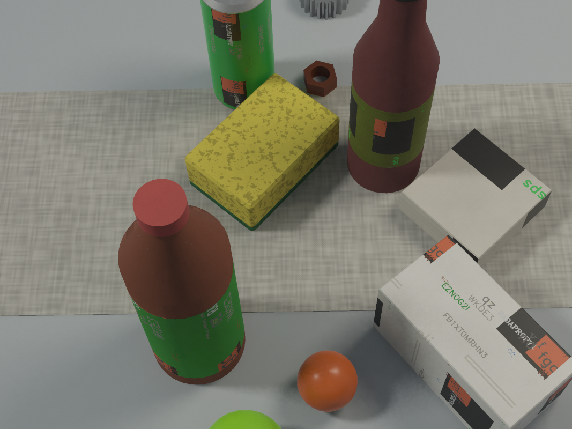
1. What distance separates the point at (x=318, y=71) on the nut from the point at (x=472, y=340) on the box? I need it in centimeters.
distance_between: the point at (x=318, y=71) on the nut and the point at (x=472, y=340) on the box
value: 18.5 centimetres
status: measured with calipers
18.5 centimetres
